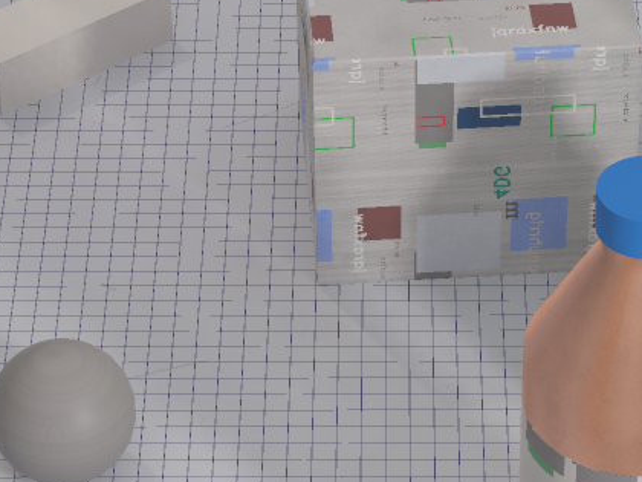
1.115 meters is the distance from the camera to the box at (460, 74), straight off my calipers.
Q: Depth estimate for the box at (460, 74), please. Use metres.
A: It's 1.115 meters.
